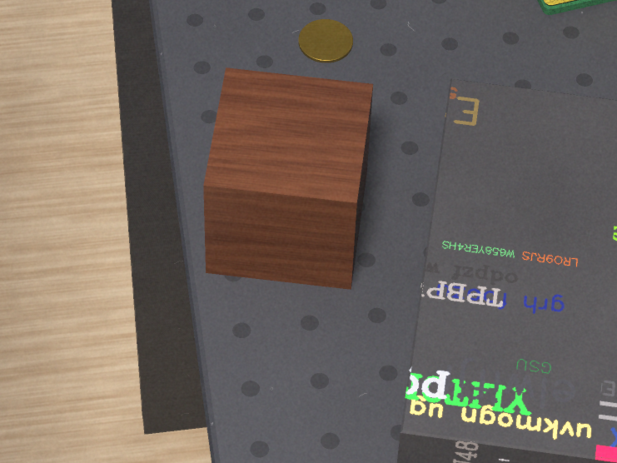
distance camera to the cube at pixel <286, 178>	0.896 meters
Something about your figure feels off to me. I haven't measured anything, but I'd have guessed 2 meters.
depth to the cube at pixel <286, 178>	0.896 meters
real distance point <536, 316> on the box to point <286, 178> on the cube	0.118 meters
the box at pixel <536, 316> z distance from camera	0.855 meters
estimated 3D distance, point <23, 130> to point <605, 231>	1.152 meters
